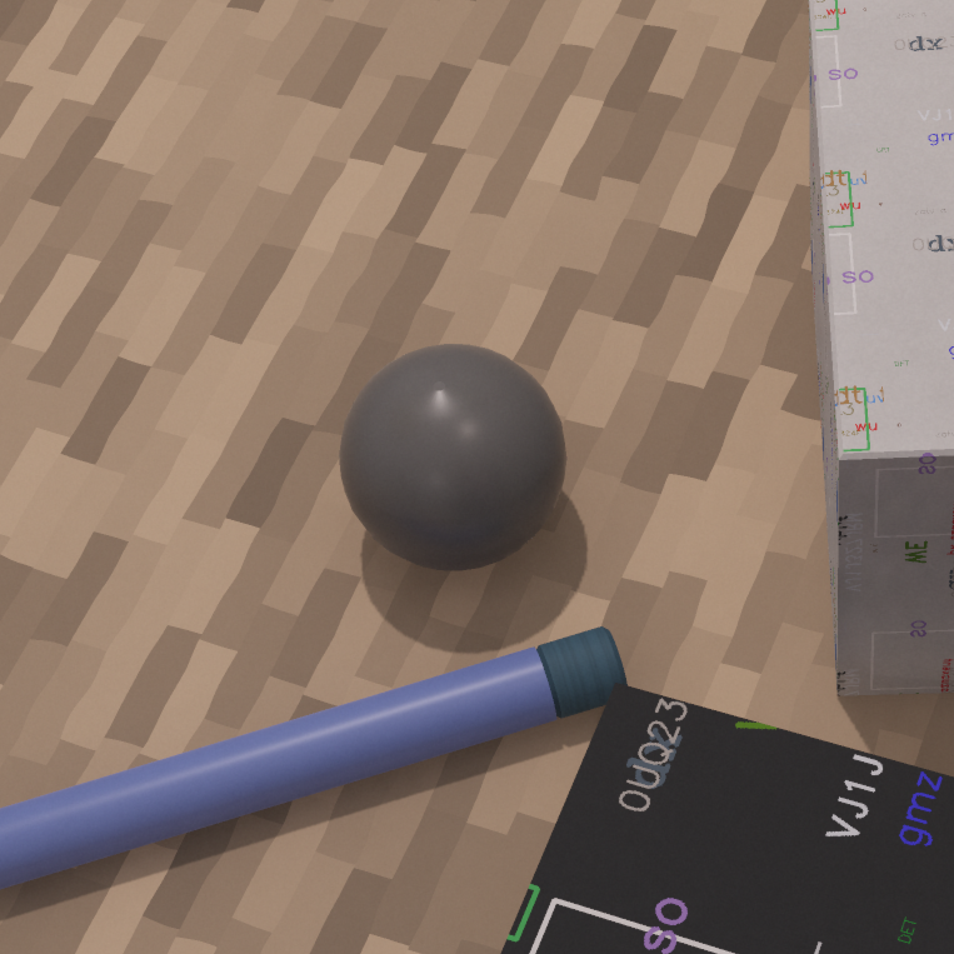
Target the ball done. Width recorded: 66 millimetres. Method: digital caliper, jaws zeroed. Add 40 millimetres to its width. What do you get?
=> 106 millimetres
